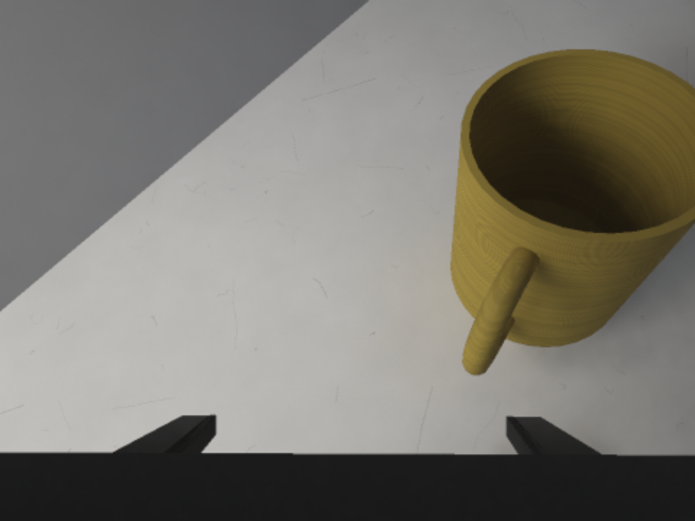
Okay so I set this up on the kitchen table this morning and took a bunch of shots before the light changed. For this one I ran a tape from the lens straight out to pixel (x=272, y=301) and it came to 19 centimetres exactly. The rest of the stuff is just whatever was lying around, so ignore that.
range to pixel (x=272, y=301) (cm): 19
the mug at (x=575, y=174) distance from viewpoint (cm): 17
